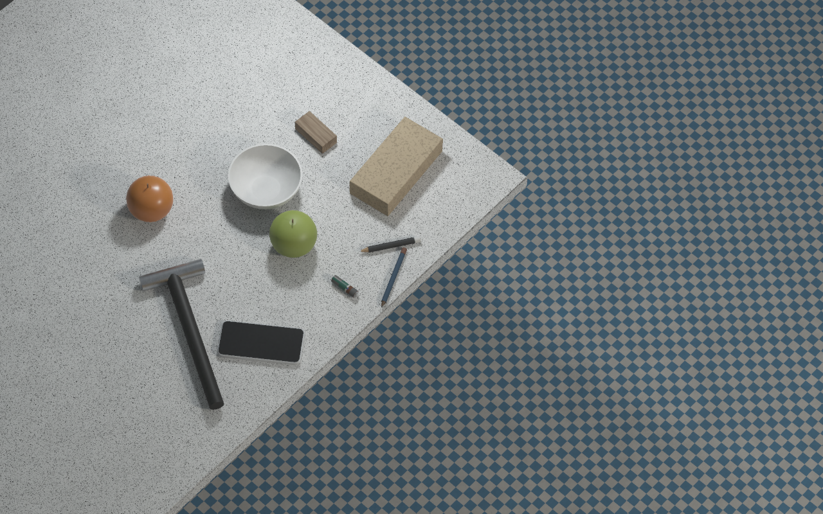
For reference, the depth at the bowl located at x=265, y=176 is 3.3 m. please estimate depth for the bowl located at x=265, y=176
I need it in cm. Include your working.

Depth = 330.0 cm (your figure)
No estimate is needed, so the answer is 330.0 cm.
